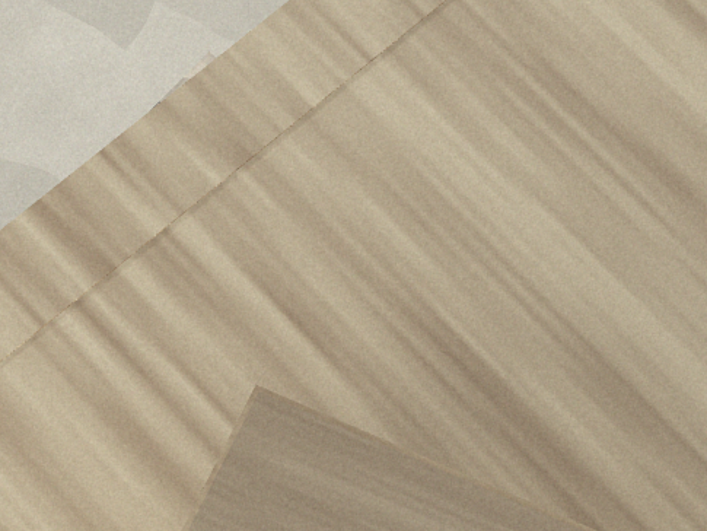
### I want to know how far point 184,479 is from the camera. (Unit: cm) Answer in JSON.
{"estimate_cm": 41.7}

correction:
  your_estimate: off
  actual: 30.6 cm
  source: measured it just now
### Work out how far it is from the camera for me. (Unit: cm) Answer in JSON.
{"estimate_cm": 30.6}

